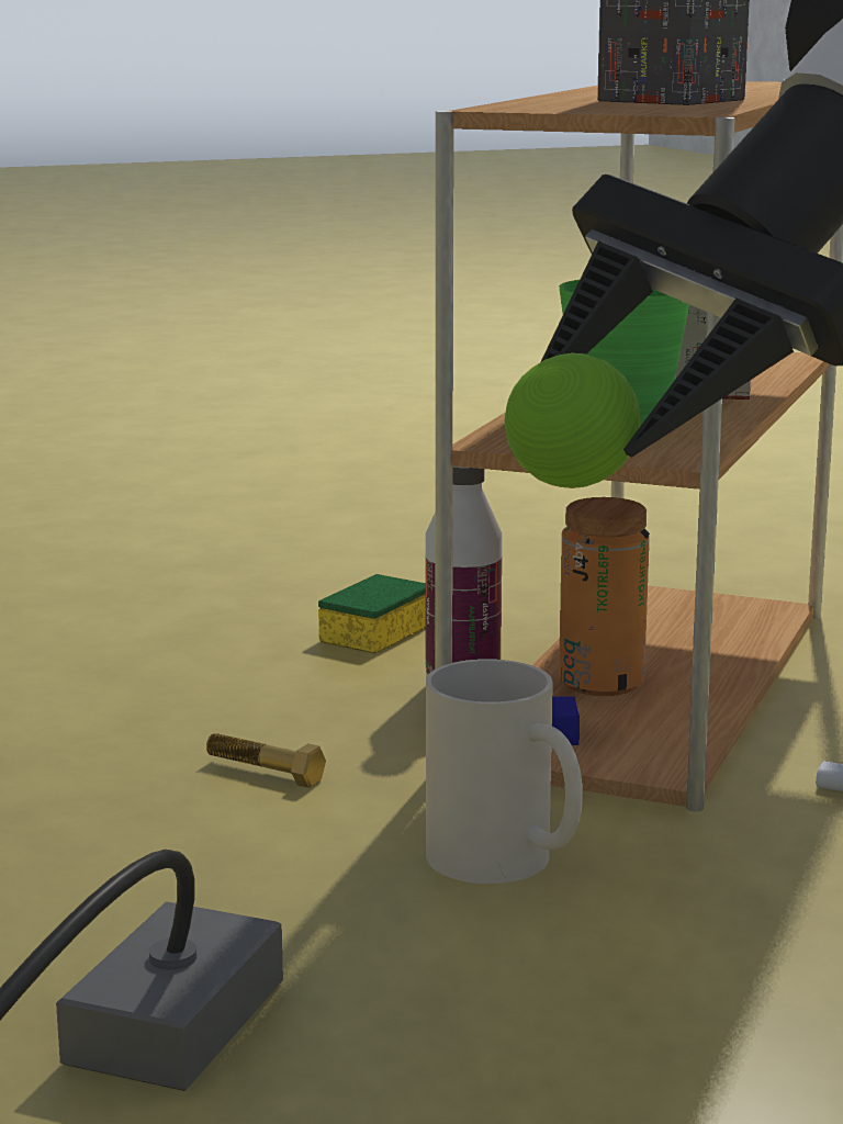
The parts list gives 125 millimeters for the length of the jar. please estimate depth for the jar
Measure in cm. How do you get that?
True size ≈ 12.5 cm, as given
Edges: (602, 695), (606, 498)
Size in the image = √((606 − 602)² + (695 − 498)²) = 197 px
Focal length ≈ 1890 px
Depth = focal length × true size / size in the image = 1890 × 12.5 / 197 = 119.9 cm
